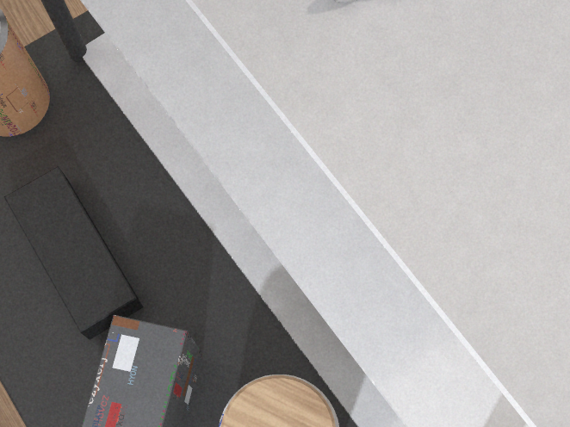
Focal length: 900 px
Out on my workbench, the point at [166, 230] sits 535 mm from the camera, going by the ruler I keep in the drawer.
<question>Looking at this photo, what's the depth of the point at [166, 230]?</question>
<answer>535 mm.</answer>
